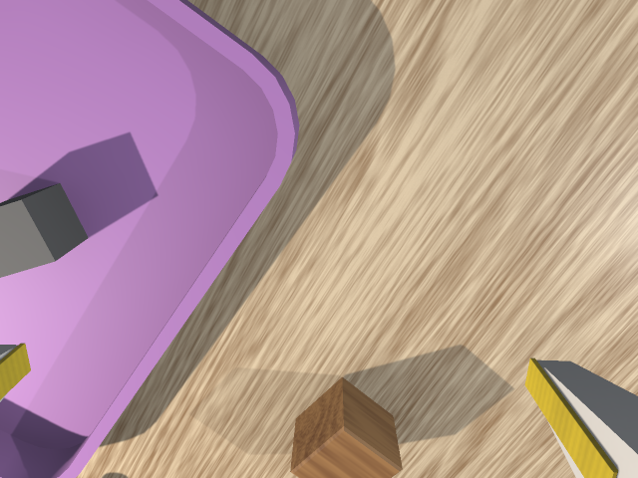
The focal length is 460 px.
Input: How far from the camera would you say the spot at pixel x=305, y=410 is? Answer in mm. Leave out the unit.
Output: 284
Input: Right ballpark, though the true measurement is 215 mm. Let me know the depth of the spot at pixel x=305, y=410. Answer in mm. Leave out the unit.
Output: 215
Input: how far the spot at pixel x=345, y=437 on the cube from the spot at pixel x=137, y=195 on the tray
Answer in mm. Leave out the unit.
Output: 125
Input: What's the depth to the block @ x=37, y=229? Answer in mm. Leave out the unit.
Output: 160
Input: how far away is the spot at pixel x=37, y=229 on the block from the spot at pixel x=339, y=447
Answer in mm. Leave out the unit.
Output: 138
